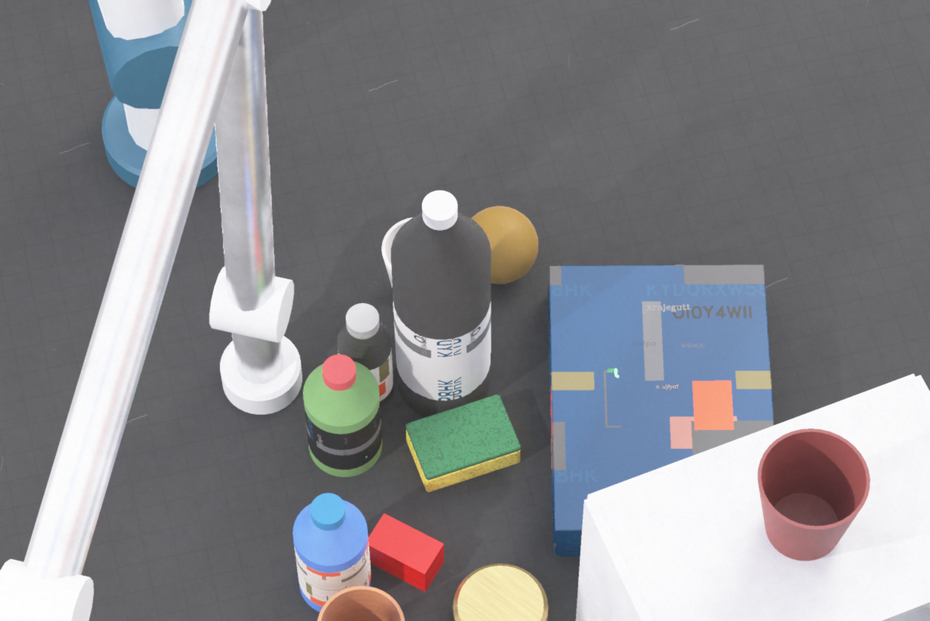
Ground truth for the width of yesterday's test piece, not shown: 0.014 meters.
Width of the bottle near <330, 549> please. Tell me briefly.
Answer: roughly 0.06 meters
